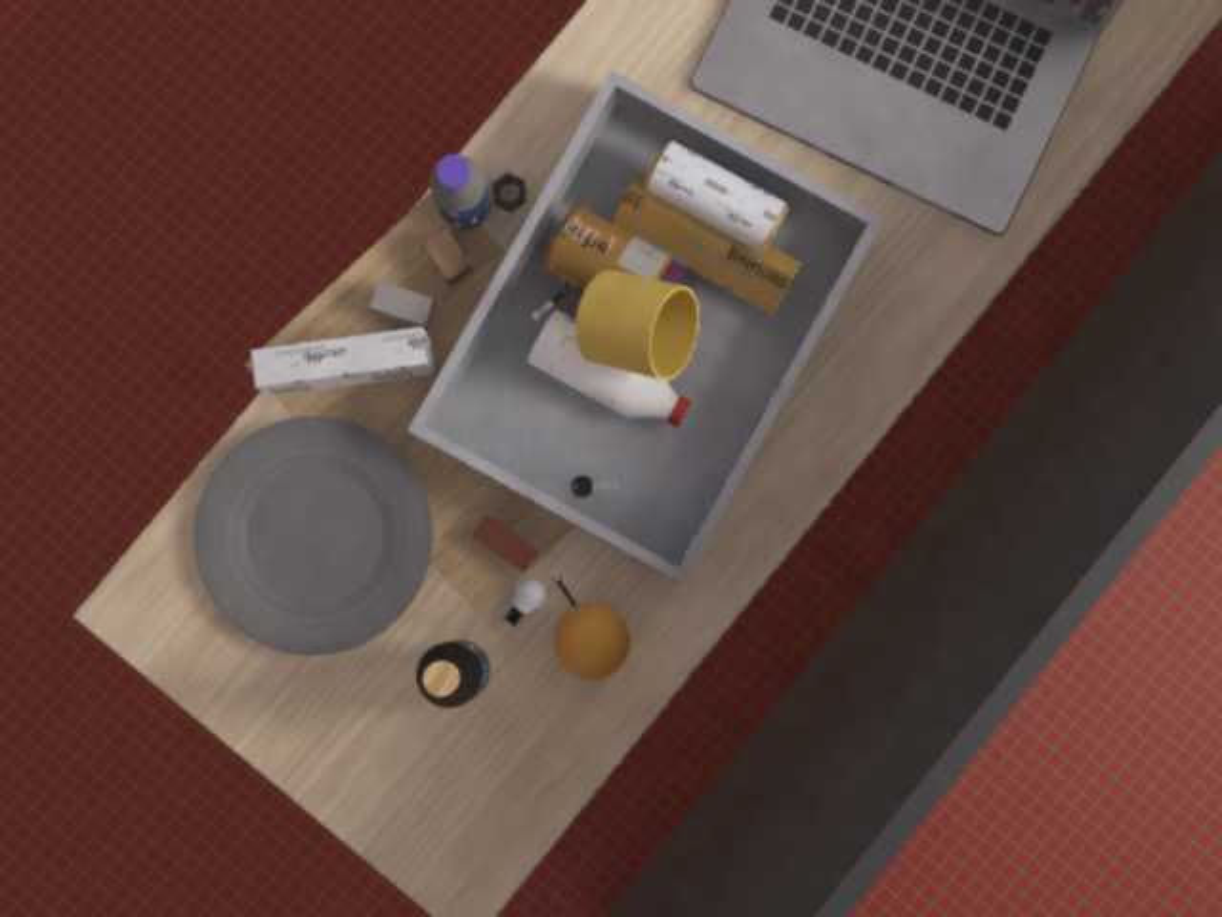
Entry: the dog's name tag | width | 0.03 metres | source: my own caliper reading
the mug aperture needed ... 0.08 metres
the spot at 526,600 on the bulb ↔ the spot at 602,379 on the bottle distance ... 0.23 metres
